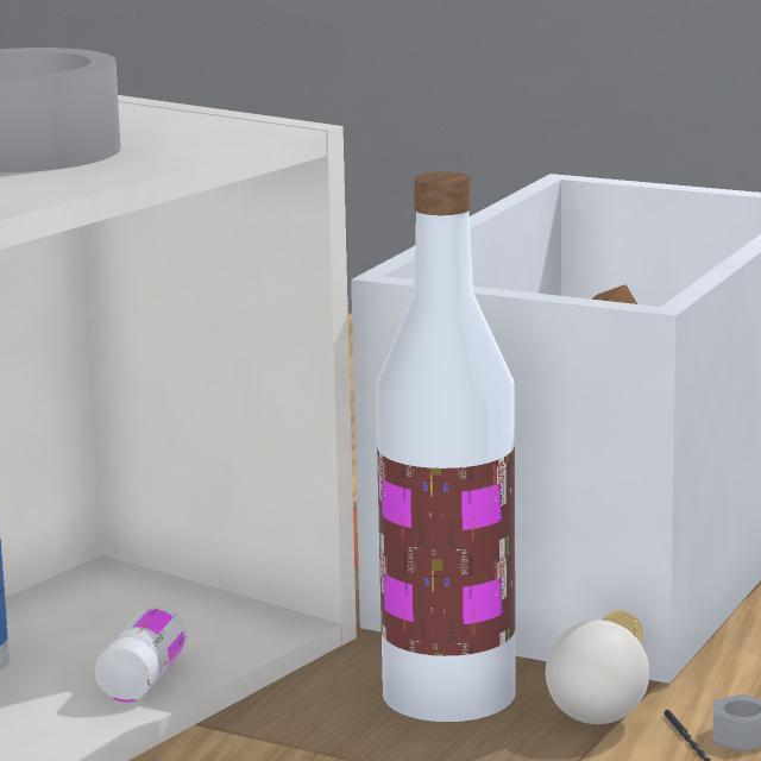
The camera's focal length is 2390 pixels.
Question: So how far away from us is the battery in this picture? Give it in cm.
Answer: 132 centimeters

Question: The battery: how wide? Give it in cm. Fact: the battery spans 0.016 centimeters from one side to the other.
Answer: 0.016 centimeters can't be right. It looks like about 3 centimeters.

